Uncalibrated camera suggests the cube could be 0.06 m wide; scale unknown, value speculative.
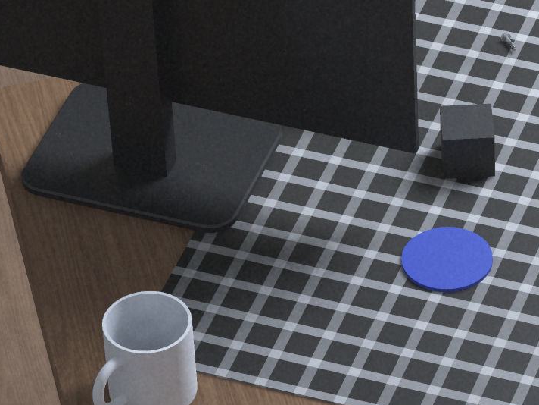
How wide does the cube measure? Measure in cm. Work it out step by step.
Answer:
Distance ~ 373.3 cm
Edge pixels: (440, 142), (494, 139)
Apparent size = sqrt((494 - 440)**2 + (142 - 139)**2) = 54 px
Focal length ~ 3920 px
Physical size = distance * apparent size / focal length = 373.3 * 54 / 3920 = 5.1 cm
